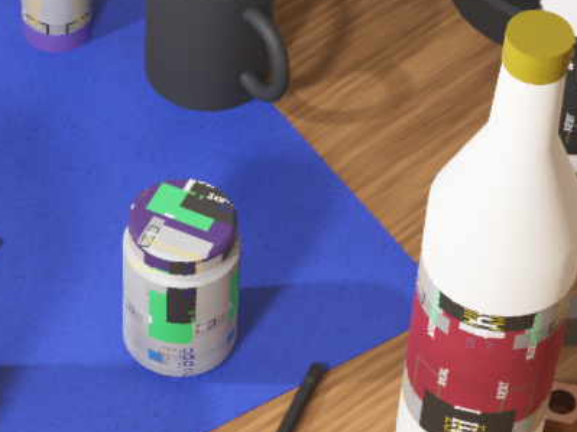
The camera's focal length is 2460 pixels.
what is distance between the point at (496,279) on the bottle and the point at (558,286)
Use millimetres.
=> 36 millimeters
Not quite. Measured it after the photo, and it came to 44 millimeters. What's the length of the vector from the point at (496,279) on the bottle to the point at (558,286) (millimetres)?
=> 44 millimeters
